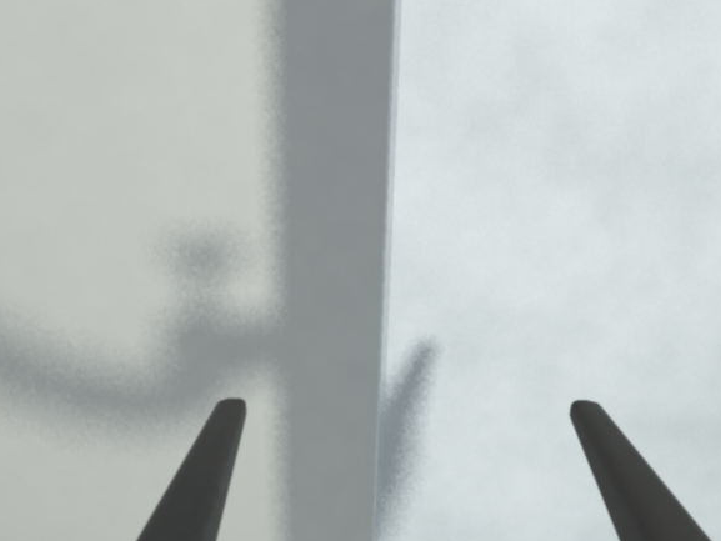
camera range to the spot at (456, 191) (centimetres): 26
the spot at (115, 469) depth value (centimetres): 108.7
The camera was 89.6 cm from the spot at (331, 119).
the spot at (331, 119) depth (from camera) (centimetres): 89.6
